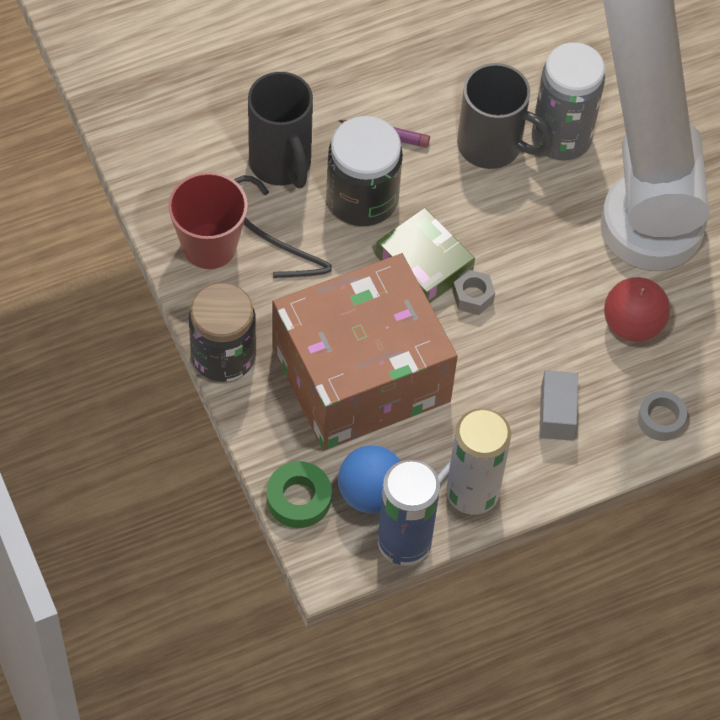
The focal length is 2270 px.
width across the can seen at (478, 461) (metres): 0.05
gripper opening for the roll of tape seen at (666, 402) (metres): 0.05
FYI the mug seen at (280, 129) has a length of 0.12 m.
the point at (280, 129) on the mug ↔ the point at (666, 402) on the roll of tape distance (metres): 0.47
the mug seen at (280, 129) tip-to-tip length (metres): 0.12
